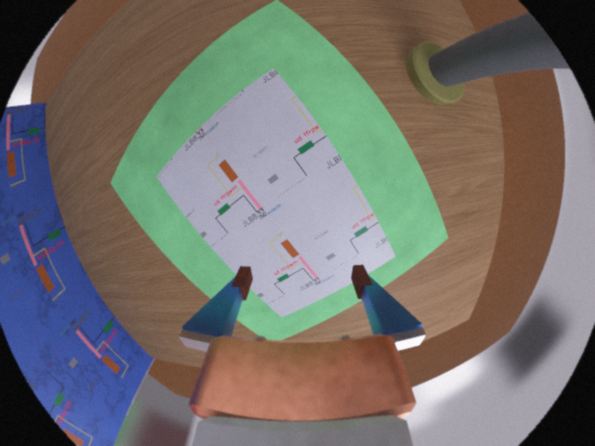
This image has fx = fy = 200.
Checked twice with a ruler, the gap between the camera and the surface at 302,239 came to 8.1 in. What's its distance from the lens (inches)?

8.1

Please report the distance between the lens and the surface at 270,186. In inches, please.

7.3

